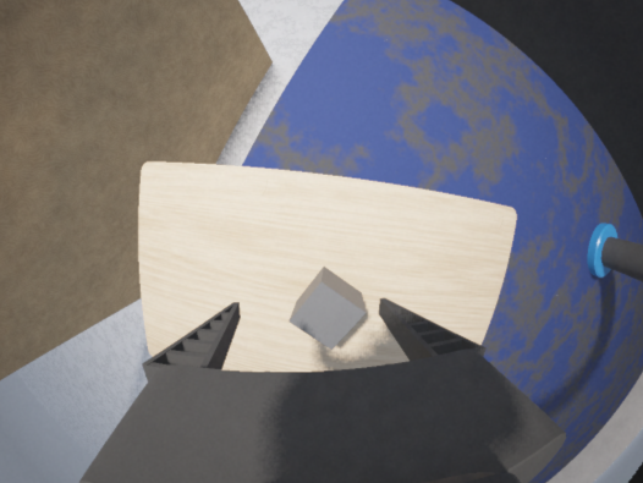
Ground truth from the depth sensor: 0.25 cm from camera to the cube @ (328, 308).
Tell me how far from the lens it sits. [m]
I think there's been a mix-up: it looks like 0.249 m, not 0.25 cm.
